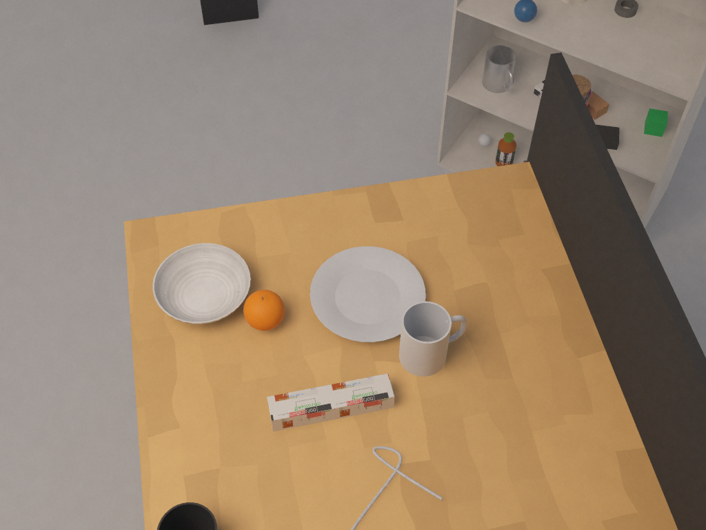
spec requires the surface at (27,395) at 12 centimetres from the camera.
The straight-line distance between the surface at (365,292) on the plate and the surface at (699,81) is 104 centimetres.
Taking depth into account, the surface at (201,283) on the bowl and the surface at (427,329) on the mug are 41 centimetres apart.
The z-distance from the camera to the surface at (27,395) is 246 centimetres.
